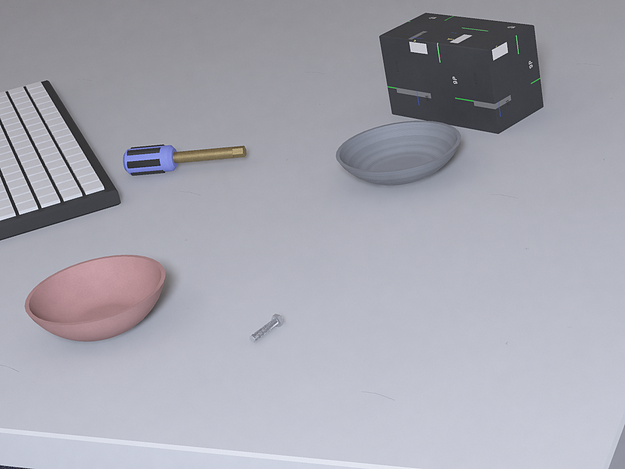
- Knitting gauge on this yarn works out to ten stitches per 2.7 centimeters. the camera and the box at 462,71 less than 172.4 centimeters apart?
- yes
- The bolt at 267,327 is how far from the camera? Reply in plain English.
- 93.9 centimeters or so.
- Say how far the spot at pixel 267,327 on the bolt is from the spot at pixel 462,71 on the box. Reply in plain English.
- Straight line: 34.4 centimeters.
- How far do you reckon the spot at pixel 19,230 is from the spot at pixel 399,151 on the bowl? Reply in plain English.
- Approximately 31.9 centimeters.
